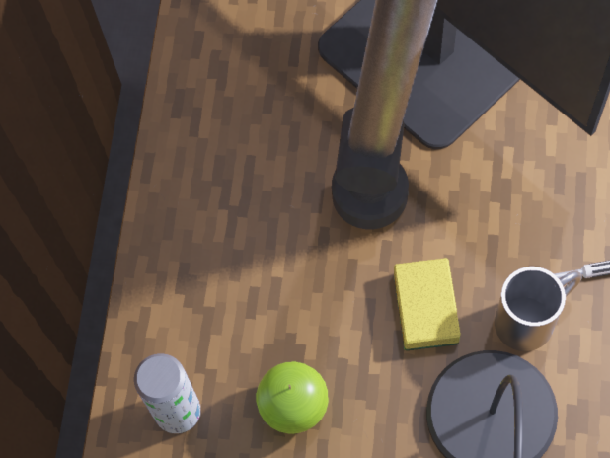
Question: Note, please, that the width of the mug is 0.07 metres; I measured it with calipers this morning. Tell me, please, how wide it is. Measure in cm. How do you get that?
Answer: Real span = 7.0 cm (from the question)
Answer: 7.0 cm
